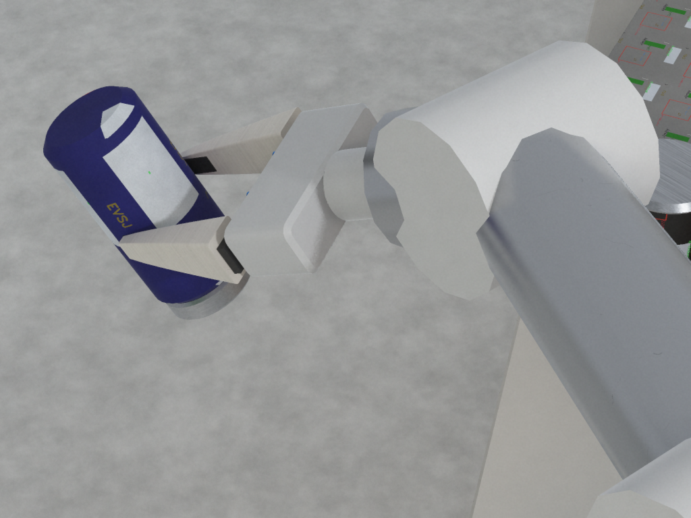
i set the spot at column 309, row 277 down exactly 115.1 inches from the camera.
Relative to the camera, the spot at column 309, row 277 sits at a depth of 115.1 inches.
